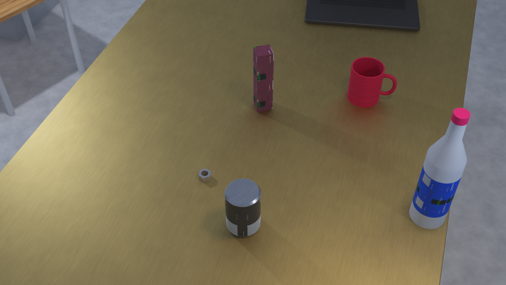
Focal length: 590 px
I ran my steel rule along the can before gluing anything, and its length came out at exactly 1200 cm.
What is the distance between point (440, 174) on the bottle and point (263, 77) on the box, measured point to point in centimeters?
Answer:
50.2 cm
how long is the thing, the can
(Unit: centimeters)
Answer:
1200 cm can't be right. It looks like about 12.4 cm.
